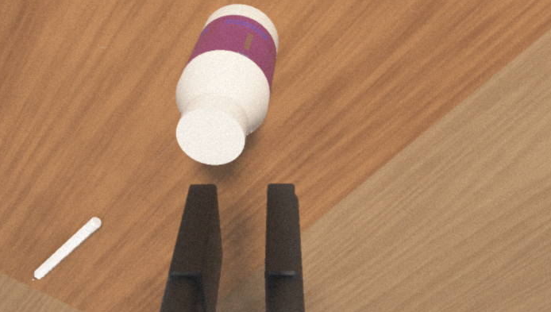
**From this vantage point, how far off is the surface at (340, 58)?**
Approx. 30 cm.

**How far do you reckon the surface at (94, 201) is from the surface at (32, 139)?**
Approx. 6 cm.

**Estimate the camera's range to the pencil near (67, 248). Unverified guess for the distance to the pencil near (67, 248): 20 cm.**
Approx. 41 cm.

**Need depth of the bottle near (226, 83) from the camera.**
Approx. 23 cm.

